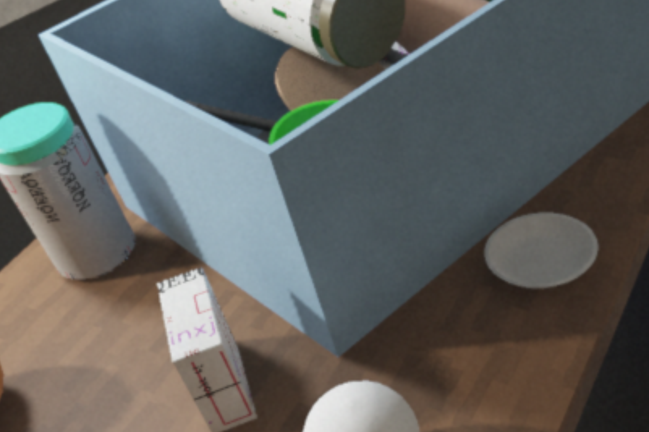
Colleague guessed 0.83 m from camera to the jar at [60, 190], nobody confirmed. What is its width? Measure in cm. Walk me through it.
Distance from the camera ≈ 64.1 cm
Edges: (21, 212), (101, 171)
Apparent size = √((101 − 21)² + (212 − 171)²) = 90 px
Focal length ≈ 830 px
Real size = distance from the camera × apparent size / focal length = 64.1 × 90 / 830 = 7.0 cm
